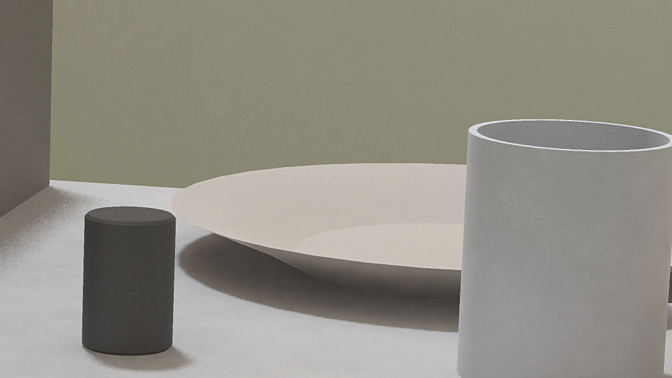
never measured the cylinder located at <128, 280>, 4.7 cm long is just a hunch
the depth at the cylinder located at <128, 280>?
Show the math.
Actual size ~ 5.6 cm
Endpoints: (127, 355), (130, 207)
Size in pixels = sqrt((130 - 127)**2 + (355 - 207)**2) = 148 px
Focal length ~ 2700 px
Depth = focal length * actual size / size in pixels = 2700 * 5.6 / 148 = 102.2 cm
